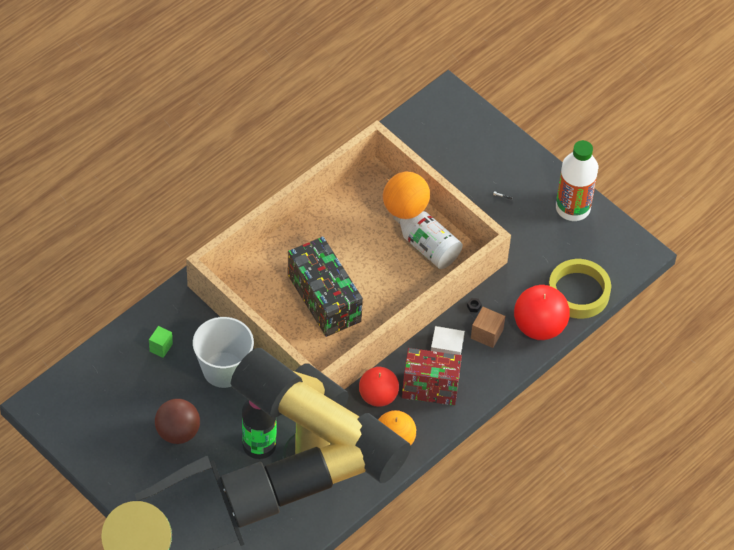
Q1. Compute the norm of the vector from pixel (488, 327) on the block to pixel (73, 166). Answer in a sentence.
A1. I'd say 1.51 m.

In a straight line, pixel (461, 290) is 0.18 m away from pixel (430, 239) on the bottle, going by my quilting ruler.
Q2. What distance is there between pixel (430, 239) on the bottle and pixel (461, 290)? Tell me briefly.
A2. From what you told me, 0.18 m.

